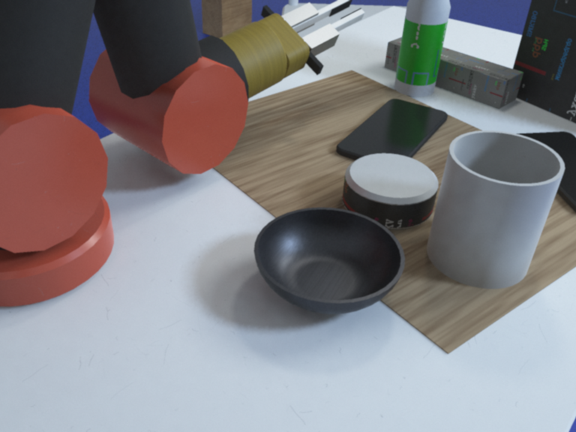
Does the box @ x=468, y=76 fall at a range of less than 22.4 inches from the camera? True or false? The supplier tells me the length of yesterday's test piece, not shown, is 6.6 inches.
False

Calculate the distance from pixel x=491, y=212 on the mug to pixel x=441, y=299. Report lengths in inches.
3.1

